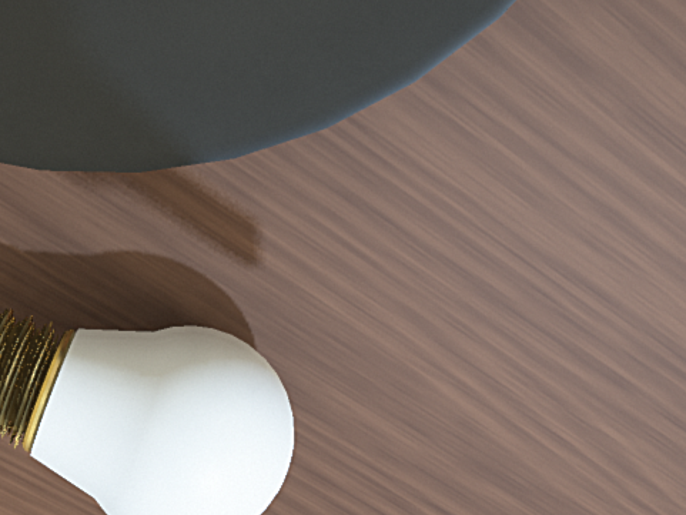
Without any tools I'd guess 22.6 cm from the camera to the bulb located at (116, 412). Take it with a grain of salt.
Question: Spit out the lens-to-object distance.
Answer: 14.9 cm

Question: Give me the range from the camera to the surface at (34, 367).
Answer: 15.4 cm

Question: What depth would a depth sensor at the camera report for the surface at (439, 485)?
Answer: 20.6 cm

